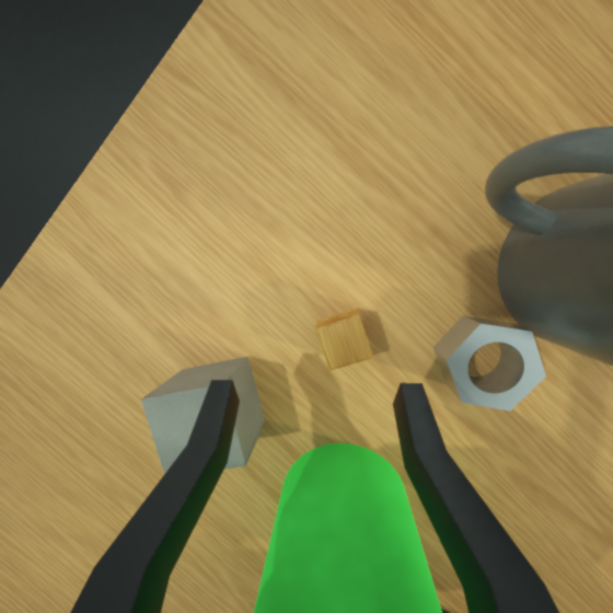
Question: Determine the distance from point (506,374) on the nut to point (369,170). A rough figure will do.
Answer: Looks like 12 cm.

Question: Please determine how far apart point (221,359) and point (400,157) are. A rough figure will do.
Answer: They're about 14 cm apart.

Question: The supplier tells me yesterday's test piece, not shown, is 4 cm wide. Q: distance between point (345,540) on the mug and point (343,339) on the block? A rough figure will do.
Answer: My estimate is 8 cm.

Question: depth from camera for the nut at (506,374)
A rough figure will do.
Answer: It's 15 cm away.

